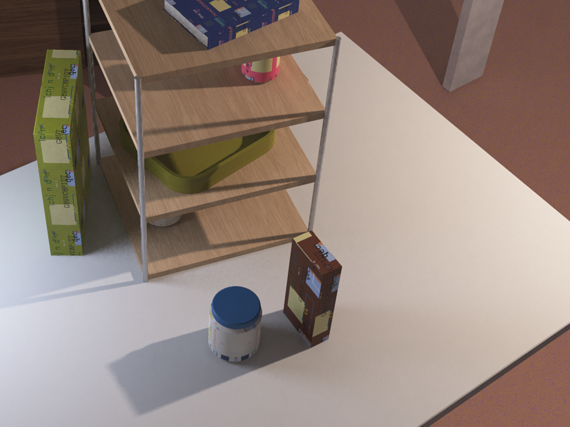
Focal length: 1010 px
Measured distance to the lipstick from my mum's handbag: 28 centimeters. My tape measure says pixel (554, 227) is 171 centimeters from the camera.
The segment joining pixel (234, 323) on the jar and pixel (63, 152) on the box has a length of 34 centimeters.
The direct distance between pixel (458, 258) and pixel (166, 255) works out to 47 centimeters.
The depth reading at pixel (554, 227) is 171 centimeters.
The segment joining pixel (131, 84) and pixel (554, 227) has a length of 76 centimeters.
